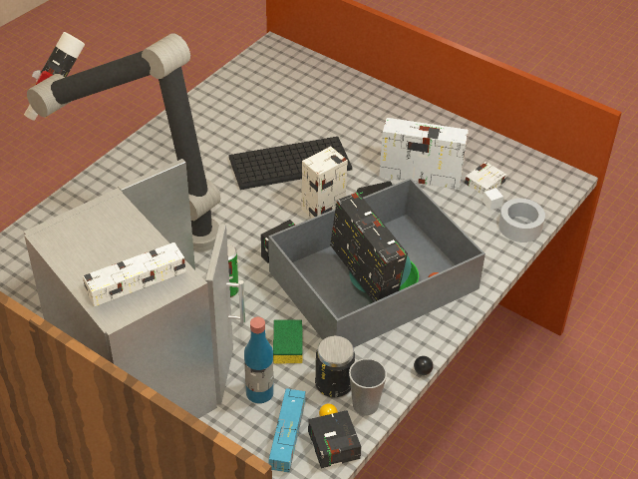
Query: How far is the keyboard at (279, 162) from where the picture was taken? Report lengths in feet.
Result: 9.6
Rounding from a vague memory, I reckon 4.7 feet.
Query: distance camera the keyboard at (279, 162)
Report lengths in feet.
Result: 9.6
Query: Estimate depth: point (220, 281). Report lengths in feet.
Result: 7.3
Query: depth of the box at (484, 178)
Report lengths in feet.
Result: 9.5
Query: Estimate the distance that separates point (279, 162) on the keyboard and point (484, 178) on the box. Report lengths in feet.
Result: 1.8
